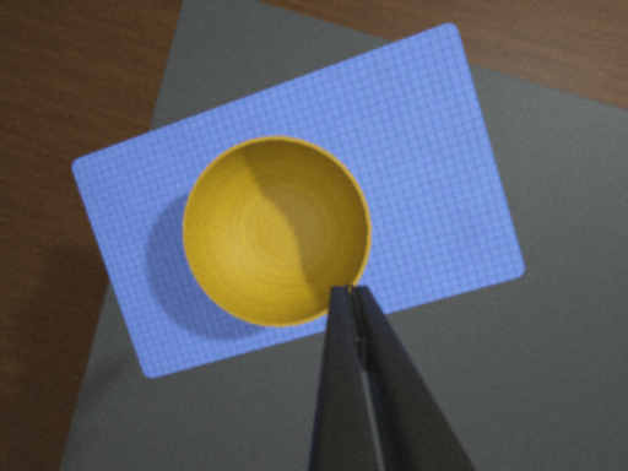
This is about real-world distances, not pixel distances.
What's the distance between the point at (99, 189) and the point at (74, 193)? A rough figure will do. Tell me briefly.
About 113cm.
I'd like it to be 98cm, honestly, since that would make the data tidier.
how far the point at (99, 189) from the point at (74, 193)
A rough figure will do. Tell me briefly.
113cm
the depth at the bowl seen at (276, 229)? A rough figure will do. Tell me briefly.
That's 27cm.
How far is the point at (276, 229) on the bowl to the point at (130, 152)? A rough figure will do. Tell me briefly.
They're about 16cm apart.
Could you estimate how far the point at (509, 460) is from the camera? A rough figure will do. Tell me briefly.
Approximately 27cm.
